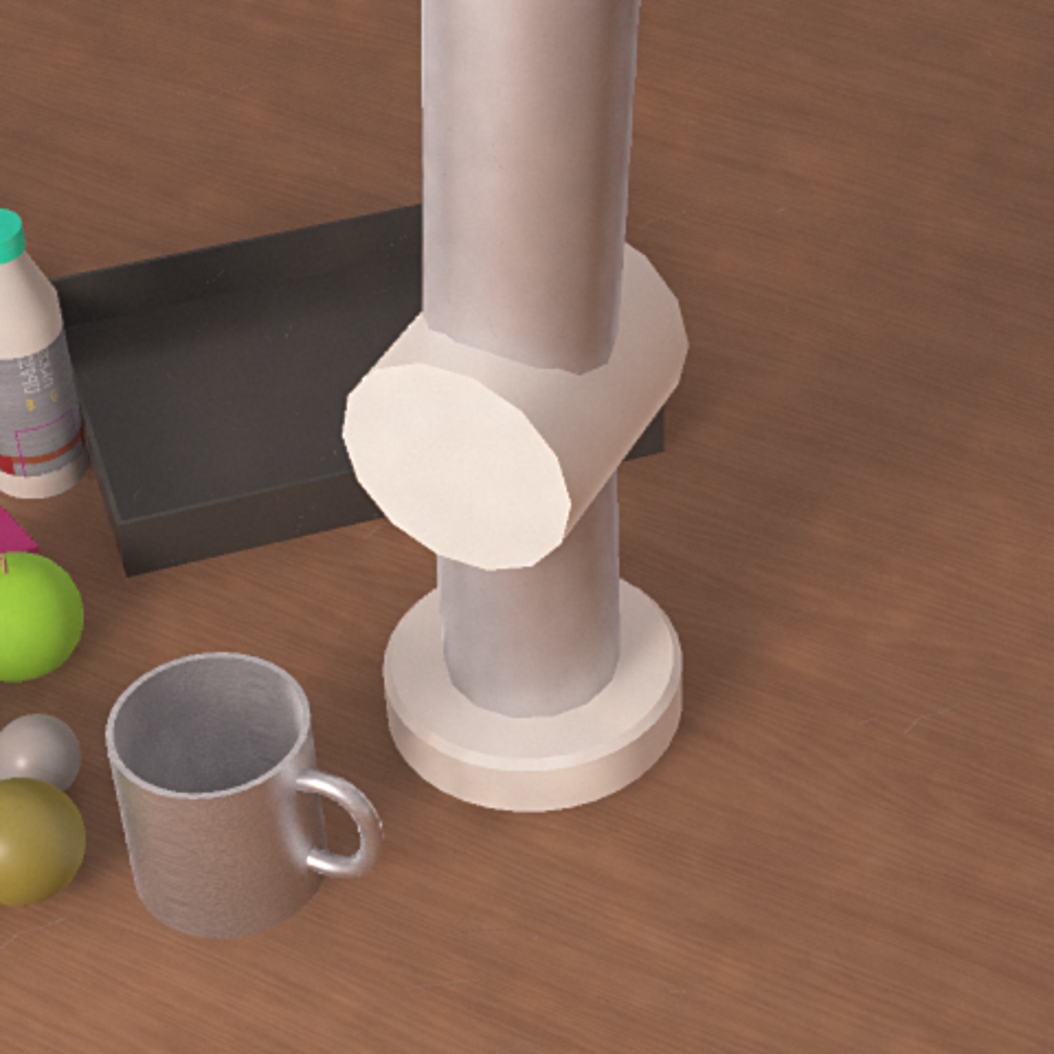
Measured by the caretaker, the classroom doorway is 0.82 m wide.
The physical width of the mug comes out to 0.09 m.
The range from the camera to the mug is 1.15 m.
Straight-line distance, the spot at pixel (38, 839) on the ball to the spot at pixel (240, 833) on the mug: 0.09 m.
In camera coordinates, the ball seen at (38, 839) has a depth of 1.17 m.
